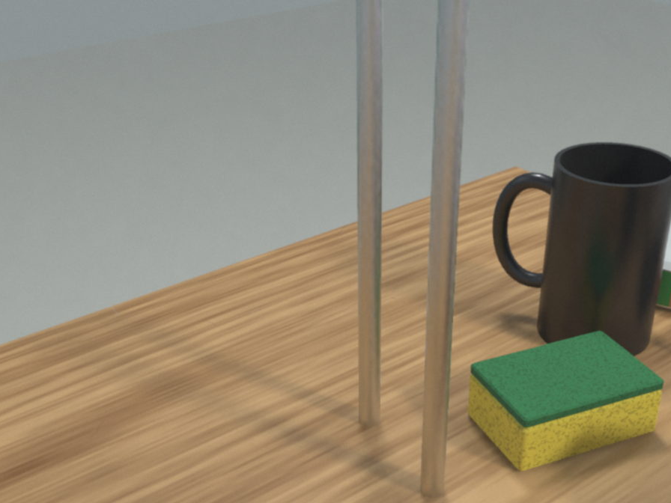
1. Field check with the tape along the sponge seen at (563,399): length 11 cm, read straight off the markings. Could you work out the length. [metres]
0.11 metres
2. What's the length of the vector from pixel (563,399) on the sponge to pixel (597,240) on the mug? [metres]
approx. 0.119 metres
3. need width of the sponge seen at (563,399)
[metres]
approx. 0.071 metres
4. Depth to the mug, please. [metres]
approx. 0.586 metres
